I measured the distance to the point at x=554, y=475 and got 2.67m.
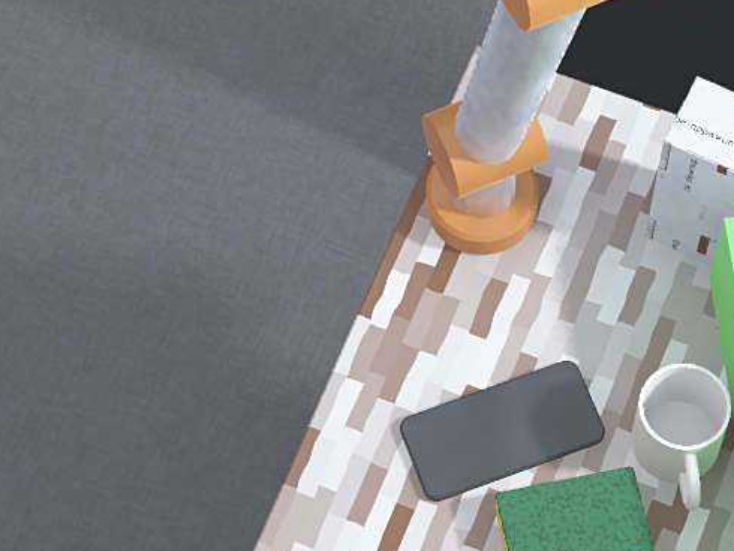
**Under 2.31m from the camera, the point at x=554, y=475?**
no

